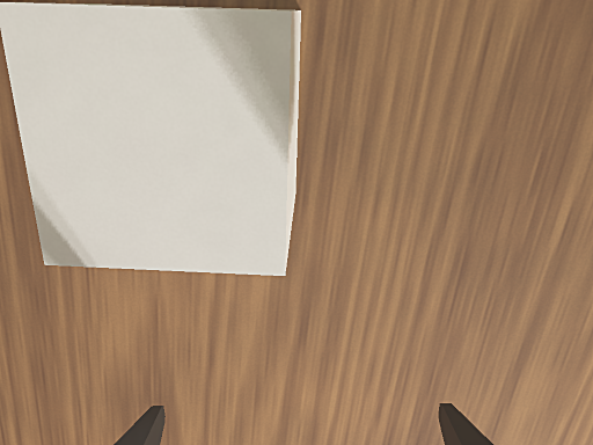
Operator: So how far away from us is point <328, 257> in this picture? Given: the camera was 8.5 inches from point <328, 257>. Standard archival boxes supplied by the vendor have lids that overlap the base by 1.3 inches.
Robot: 8.5 inches.
